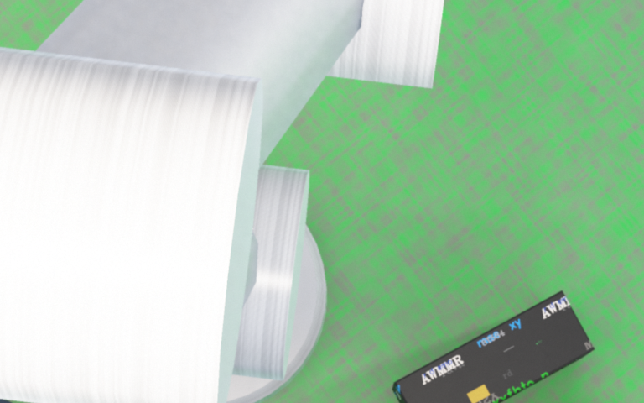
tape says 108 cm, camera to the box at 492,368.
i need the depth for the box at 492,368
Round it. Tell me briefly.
Along the camera's viewing axis, the box at 492,368 is 108 cm out.
